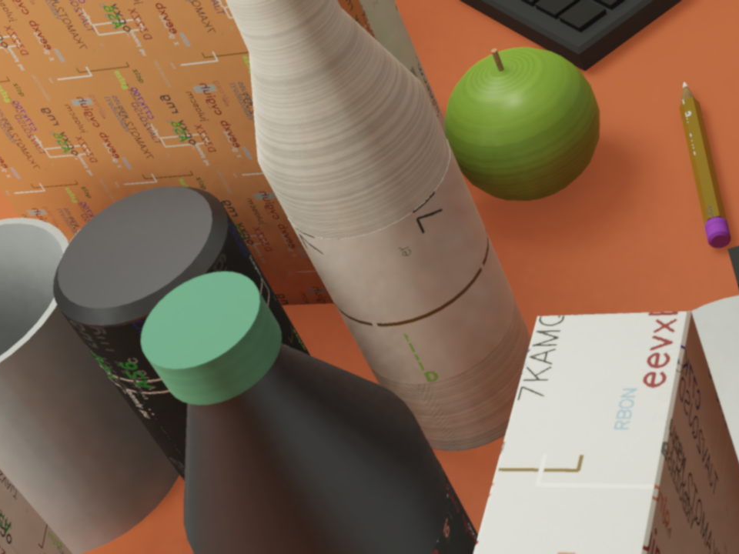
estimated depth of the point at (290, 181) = 48 centimetres
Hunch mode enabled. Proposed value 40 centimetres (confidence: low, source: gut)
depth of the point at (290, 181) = 48 centimetres
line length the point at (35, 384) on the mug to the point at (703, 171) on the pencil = 28 centimetres
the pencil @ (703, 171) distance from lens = 61 centimetres
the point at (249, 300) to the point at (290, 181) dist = 14 centimetres
